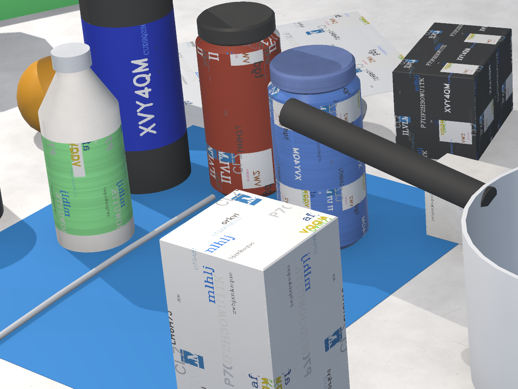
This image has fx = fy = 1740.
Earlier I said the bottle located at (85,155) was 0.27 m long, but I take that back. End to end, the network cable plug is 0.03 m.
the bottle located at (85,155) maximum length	0.17 m
